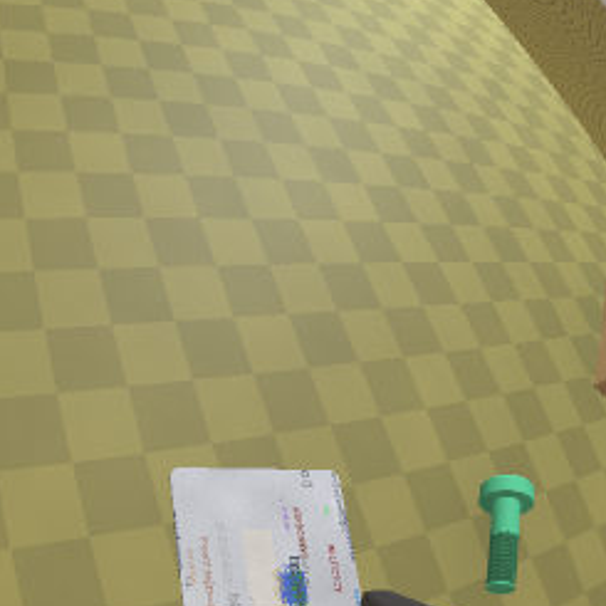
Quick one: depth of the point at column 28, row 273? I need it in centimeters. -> 20.3
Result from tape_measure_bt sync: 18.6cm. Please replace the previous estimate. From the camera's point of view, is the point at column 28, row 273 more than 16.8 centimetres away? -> Yes
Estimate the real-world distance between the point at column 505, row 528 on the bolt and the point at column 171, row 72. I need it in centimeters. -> 20.5
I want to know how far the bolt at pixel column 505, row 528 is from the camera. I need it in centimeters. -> 19.7
